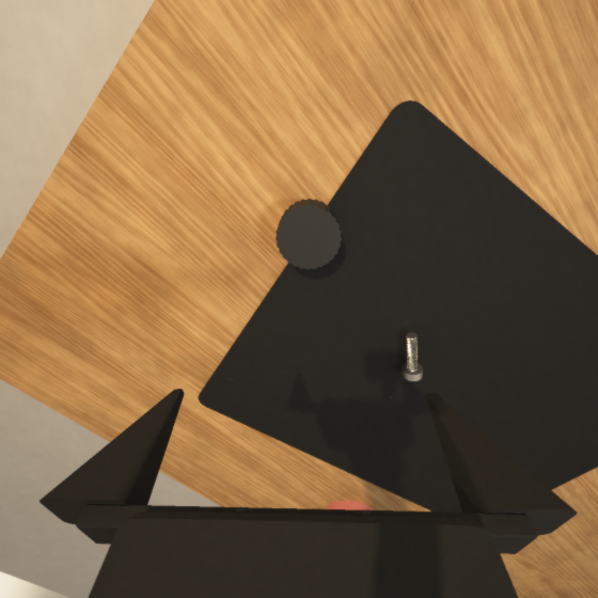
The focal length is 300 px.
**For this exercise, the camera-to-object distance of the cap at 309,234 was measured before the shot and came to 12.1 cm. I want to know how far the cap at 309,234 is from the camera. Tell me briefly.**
The depth of the cap at 309,234 is 12.1 cm.

